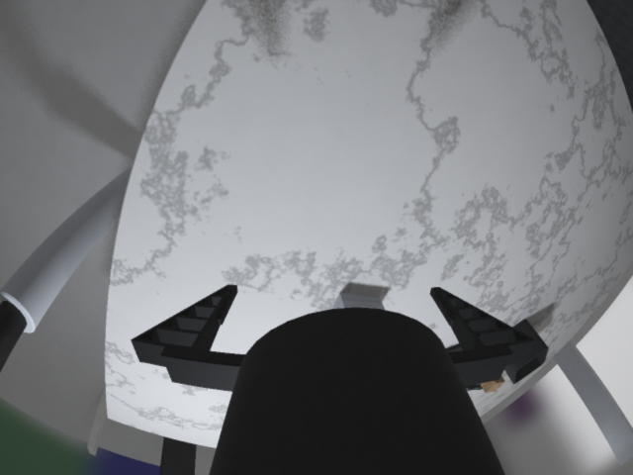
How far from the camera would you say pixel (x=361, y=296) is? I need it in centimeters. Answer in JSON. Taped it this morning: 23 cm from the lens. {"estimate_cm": 23}
